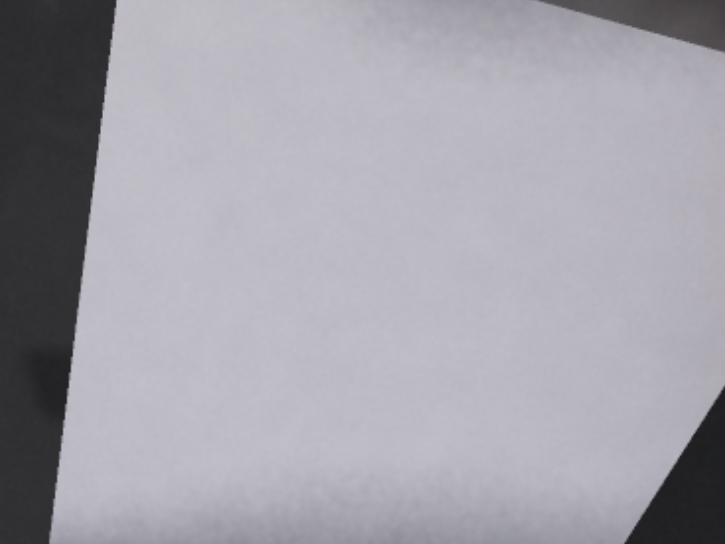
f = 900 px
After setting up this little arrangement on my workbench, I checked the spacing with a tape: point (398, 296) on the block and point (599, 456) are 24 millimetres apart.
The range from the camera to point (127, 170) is 63 millimetres.
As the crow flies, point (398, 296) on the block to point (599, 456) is 24 millimetres.
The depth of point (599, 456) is 77 millimetres.
